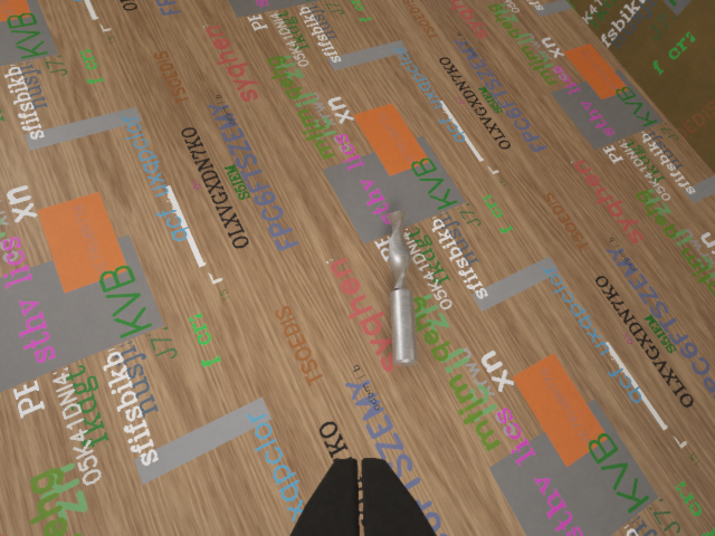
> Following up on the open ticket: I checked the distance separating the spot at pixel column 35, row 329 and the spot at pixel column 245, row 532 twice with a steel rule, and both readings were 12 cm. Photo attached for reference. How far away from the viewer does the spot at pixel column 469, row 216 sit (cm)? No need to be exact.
25 cm
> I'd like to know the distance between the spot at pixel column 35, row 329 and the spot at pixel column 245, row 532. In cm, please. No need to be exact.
12 cm
